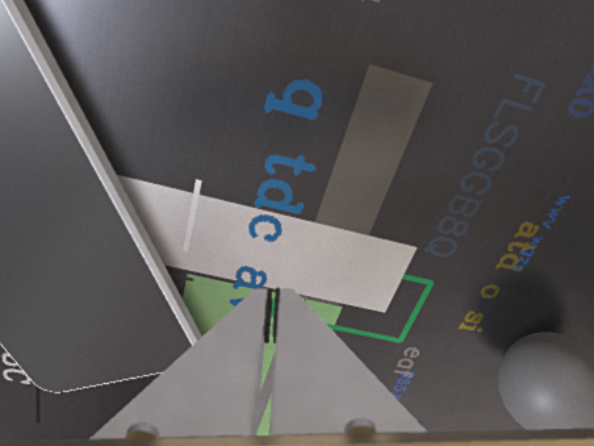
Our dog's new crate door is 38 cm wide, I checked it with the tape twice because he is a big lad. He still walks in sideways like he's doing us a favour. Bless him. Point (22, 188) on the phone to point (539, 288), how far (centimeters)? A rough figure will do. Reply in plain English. Just about 19 cm.
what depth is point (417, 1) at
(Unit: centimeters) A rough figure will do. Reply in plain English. Its depth is about 14 cm.
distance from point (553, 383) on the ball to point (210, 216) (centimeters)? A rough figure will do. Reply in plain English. Approximately 14 cm.
